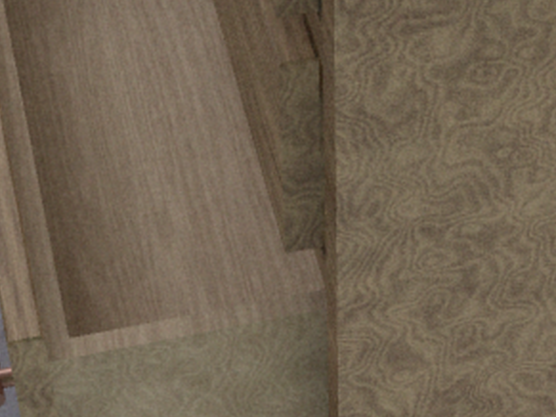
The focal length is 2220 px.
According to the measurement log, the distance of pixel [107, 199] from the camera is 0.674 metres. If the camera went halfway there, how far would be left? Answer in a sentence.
Going by the figure you gave, it's 0.337 metres.
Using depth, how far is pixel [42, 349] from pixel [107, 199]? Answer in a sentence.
It comes to 0.12 metres.
